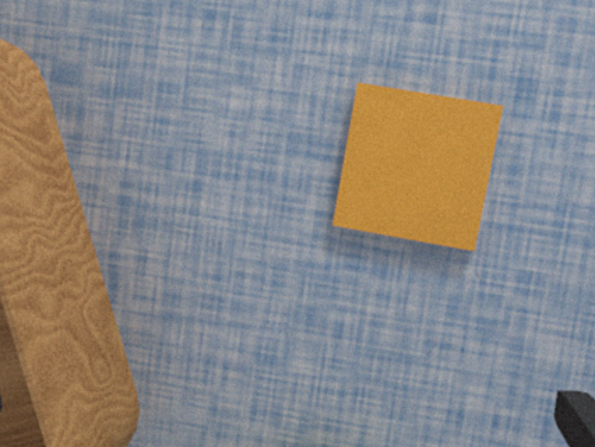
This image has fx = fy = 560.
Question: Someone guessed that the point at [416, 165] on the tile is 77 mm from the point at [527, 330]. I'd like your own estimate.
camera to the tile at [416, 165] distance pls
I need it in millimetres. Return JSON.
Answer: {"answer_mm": 252}

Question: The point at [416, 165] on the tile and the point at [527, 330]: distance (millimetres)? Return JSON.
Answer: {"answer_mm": 92}

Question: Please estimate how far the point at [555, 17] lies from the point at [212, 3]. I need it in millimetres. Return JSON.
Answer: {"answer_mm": 158}

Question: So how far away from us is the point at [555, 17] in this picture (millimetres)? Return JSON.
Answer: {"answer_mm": 246}

